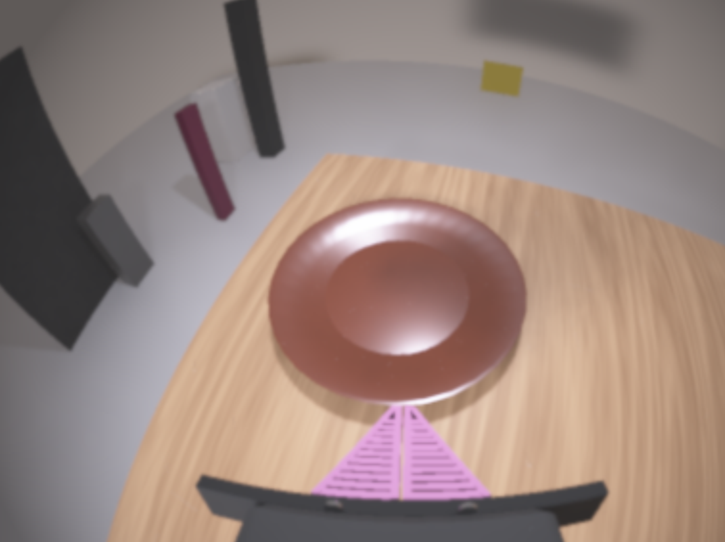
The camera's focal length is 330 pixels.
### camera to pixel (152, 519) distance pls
around 172 mm

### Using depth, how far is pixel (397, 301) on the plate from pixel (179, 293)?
around 1493 mm

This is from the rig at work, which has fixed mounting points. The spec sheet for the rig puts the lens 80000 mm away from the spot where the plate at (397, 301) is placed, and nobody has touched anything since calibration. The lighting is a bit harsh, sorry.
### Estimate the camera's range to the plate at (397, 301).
About 279 mm, going by the photo. Is 80000 mm a typo?

